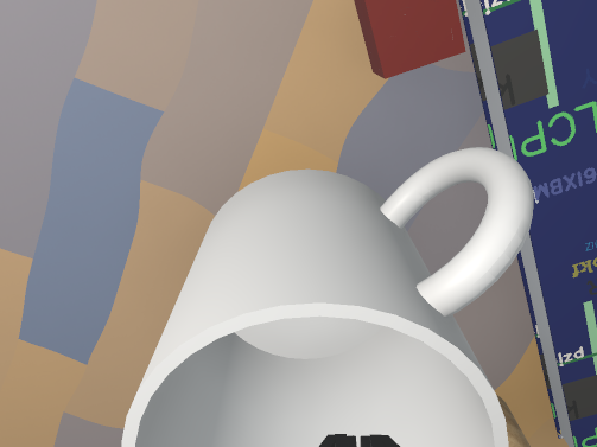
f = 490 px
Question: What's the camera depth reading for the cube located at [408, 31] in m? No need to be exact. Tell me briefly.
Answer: Roughly 0.14 m.

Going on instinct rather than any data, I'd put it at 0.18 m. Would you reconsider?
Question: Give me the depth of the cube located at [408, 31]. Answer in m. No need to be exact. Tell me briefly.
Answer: It's 0.14 m away.

